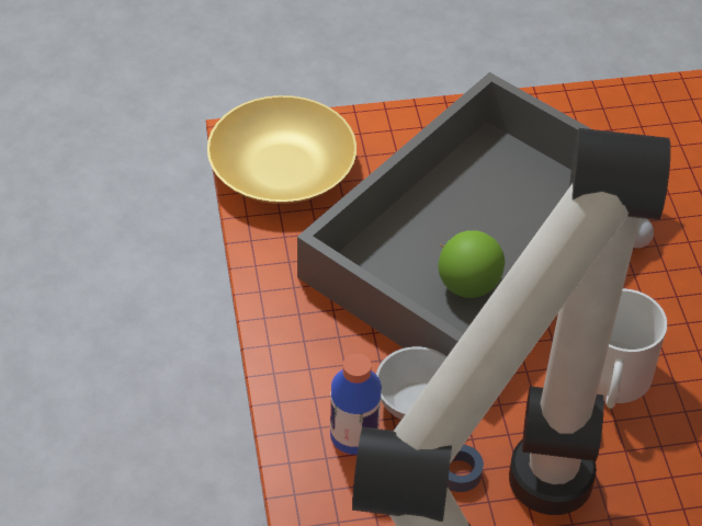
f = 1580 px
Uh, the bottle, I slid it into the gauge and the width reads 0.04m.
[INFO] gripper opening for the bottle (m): 0.04
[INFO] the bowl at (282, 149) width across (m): 0.14
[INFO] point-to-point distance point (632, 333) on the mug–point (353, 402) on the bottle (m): 0.28
